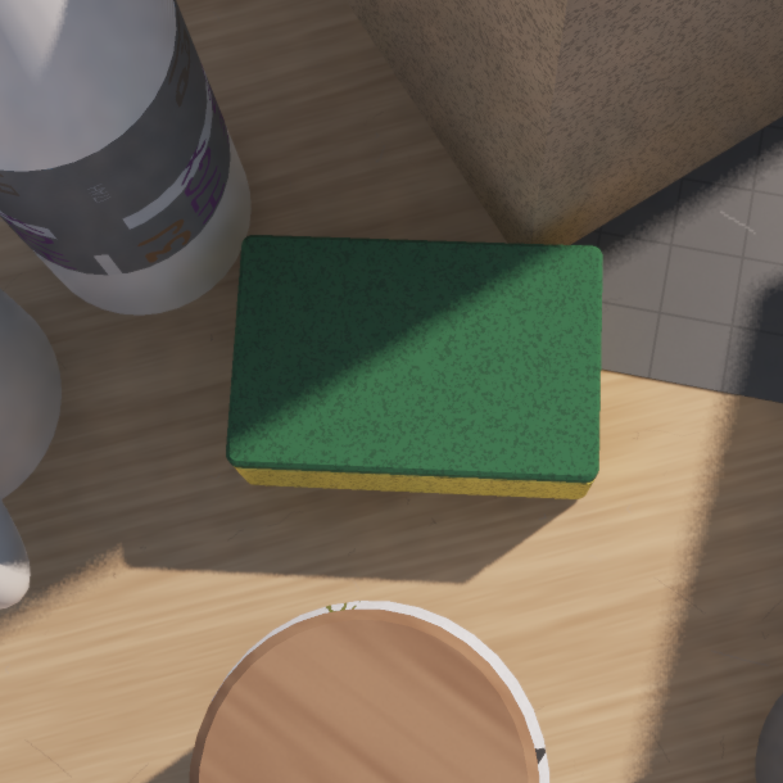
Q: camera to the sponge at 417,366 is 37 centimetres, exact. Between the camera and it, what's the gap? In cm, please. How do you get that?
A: Depth = 37.0 cm, as given
Answer: 37.0 cm
